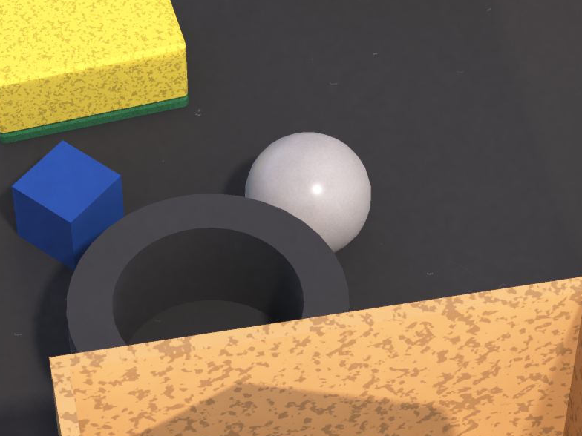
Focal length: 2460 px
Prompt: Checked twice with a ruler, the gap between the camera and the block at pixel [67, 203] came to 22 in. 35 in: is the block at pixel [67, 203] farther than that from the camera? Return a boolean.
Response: false

